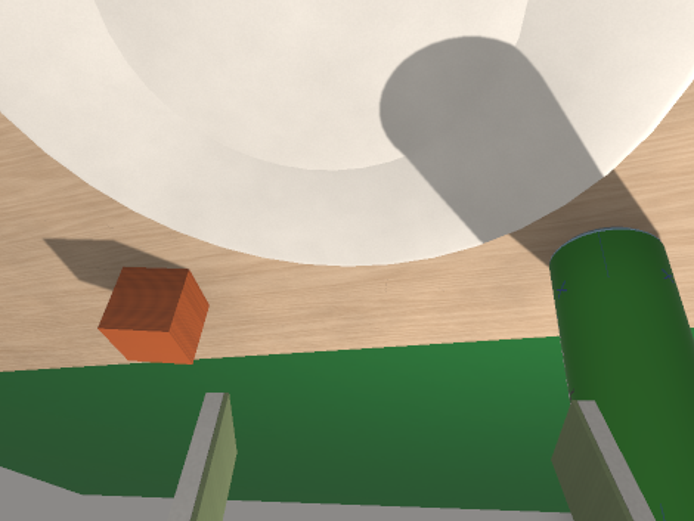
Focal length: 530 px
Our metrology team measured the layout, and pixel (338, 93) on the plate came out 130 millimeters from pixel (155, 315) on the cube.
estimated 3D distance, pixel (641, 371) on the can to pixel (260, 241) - 129 millimeters.
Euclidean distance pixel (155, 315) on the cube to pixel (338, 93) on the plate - 130 millimeters.
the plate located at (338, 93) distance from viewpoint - 149 millimeters.
